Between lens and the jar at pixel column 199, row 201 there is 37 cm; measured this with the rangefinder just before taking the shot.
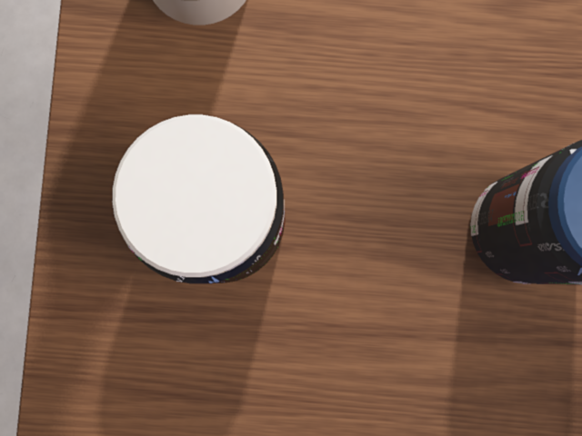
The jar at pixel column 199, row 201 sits 37 cm from the camera.
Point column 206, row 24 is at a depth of 53 cm.
